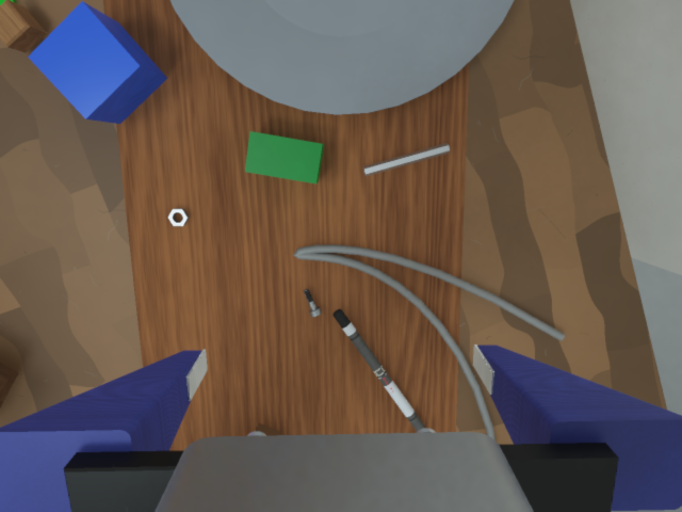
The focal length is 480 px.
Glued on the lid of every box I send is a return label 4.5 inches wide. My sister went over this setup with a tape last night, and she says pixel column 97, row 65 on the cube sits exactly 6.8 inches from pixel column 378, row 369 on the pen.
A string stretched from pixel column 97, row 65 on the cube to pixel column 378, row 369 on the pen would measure 6.8 inches.
